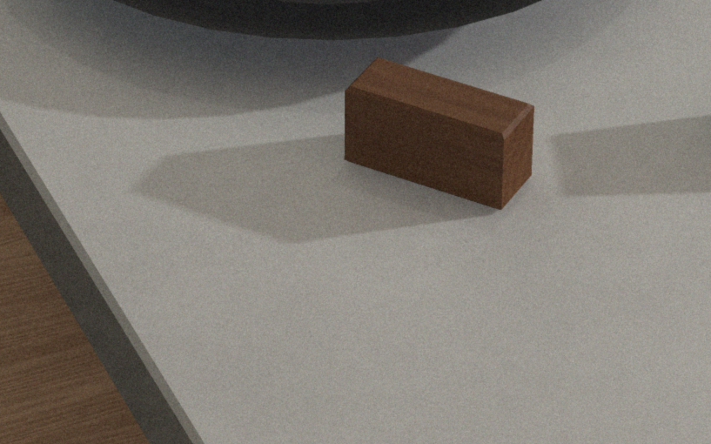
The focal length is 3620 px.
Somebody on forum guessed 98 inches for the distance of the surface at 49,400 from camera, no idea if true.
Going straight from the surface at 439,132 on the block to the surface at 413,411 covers 4 inches.
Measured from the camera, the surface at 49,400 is 86 inches away.
